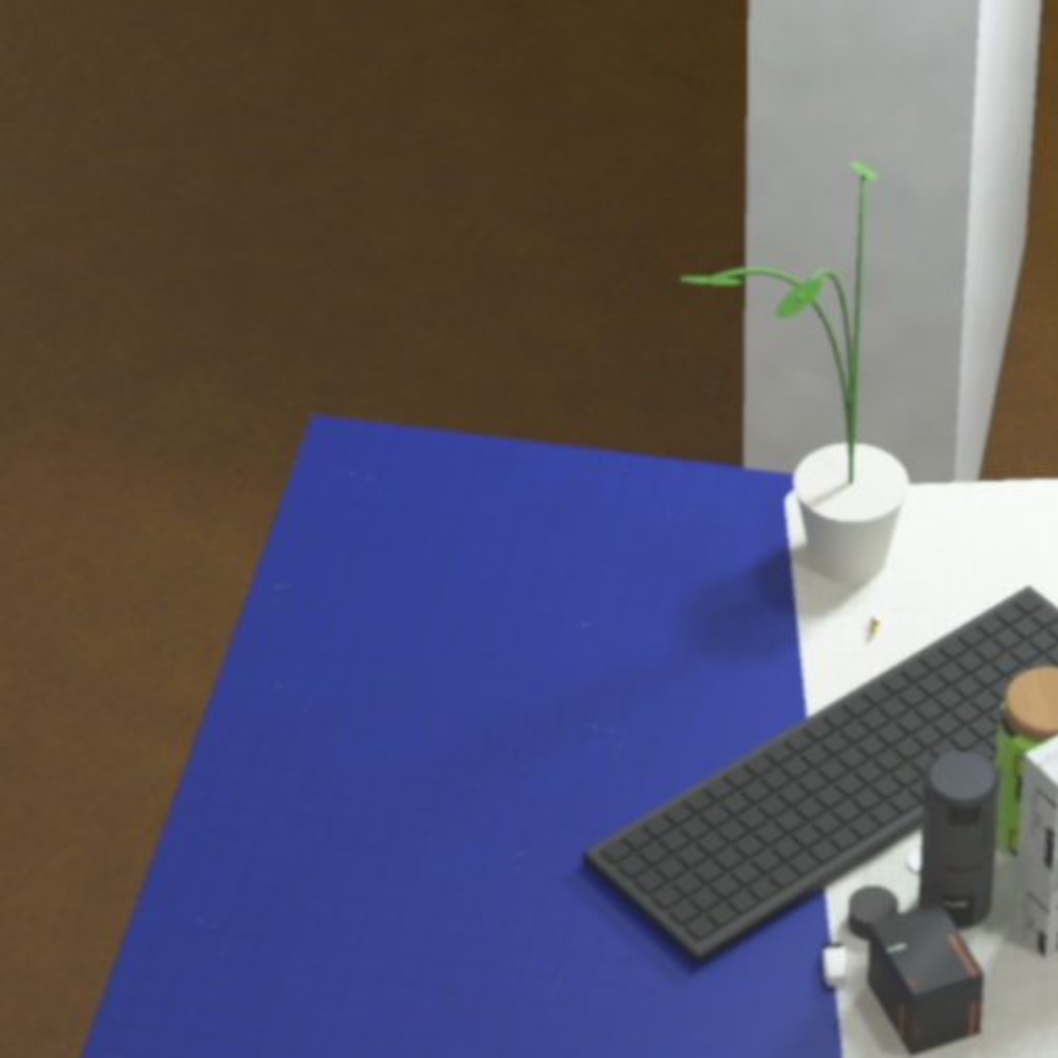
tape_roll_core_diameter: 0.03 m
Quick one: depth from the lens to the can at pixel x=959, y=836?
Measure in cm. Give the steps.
Real size: about 5.1 cm
Opposite edges: (922, 838), (995, 842)
Size in pixels = sqrt((995 - 922)^2 + (842 - 838)^2) = 73 px
Focal length: about 4570 px
Distance = focal length * real size / size in pixels = 4570 * 5.1 / 73 = 319.3 cm
